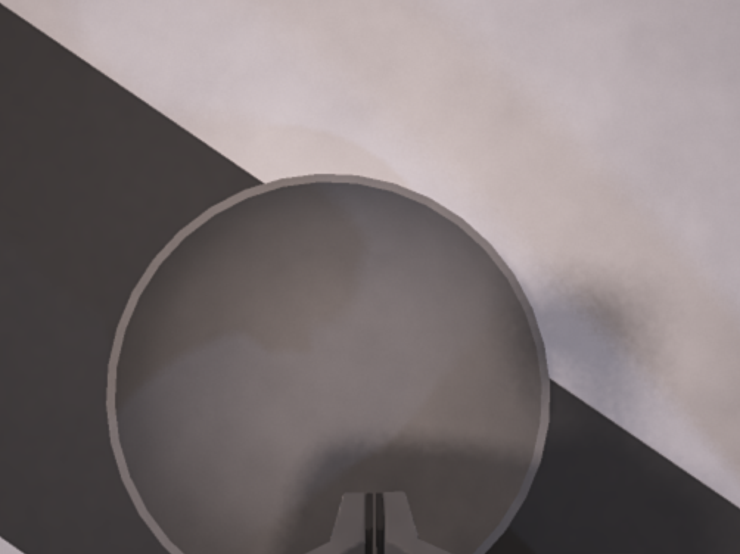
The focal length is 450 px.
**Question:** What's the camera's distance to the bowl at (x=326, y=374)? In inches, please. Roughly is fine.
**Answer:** Roughly 8 in.

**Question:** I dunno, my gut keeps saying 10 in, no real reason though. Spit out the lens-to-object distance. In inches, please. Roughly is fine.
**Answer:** Roughly 8 in.

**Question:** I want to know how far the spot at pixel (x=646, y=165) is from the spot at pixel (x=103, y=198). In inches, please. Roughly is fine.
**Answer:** Roughly 10 in.

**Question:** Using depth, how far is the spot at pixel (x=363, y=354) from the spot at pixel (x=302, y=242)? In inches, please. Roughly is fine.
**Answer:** Roughly 2 in.

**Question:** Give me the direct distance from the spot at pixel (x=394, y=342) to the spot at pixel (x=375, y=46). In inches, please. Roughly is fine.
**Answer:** Roughly 6 in.

